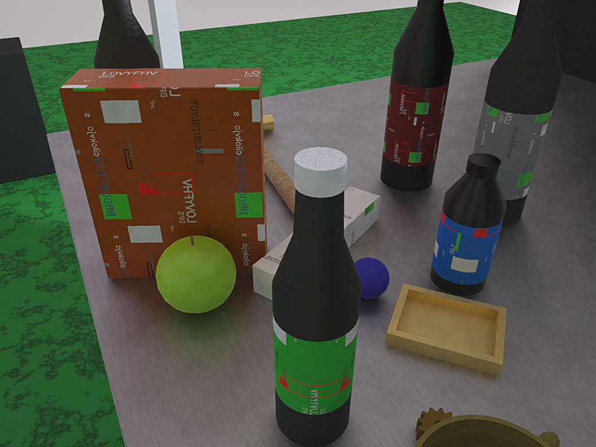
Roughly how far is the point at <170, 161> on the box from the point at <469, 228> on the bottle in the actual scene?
Around 0.294 m.
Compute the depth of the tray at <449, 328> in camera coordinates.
0.492 m, roughly.
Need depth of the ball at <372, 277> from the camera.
0.505 m or so.
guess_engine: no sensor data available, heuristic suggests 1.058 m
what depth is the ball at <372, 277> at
Somewhere near 0.505 m.
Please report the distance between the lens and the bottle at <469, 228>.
0.491 m.
